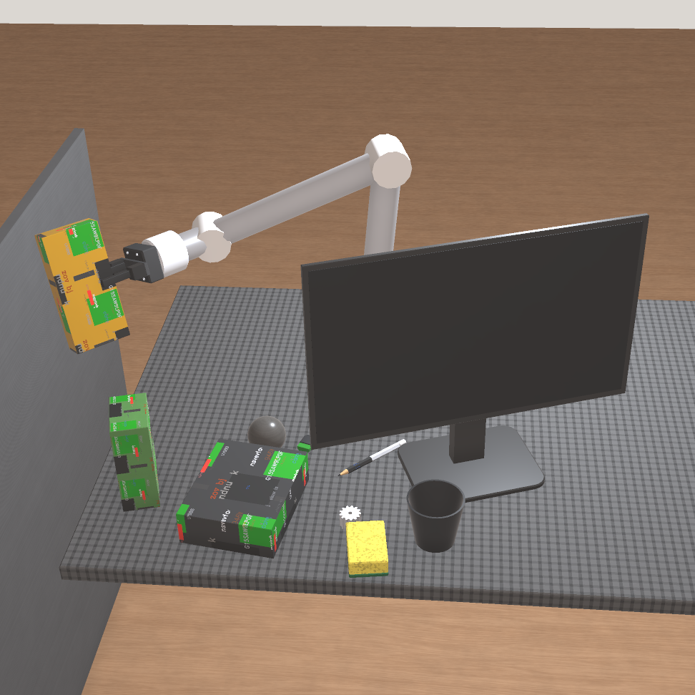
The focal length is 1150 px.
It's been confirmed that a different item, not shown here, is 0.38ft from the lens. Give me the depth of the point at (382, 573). 6ft
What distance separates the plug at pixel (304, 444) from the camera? 7ft
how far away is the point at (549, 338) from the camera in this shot 6ft
